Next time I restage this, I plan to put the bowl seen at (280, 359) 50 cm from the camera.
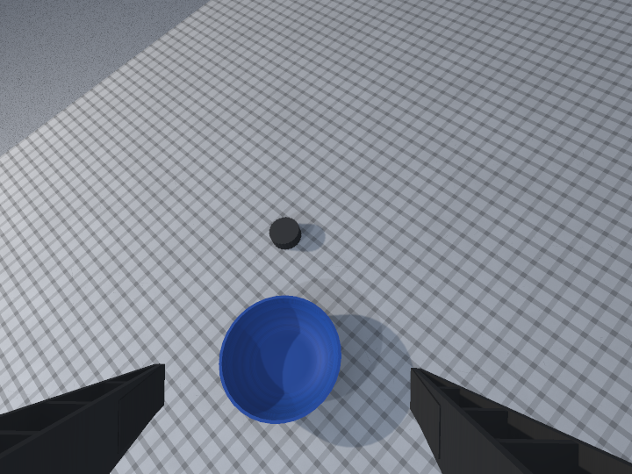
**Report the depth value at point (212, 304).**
47 cm

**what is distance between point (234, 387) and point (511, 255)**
32 cm

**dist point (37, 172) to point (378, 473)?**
62 cm

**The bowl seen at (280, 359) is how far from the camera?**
42 cm

